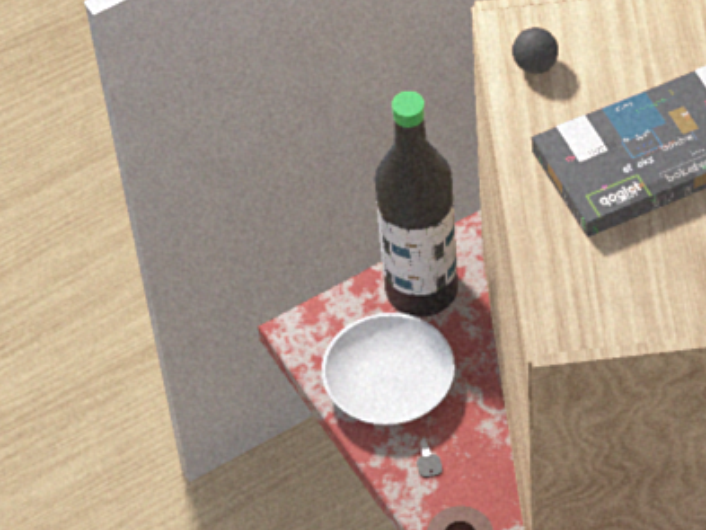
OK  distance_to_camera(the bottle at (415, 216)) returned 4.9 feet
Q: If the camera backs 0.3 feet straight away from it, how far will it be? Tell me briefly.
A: It works out to 5.2 feet.
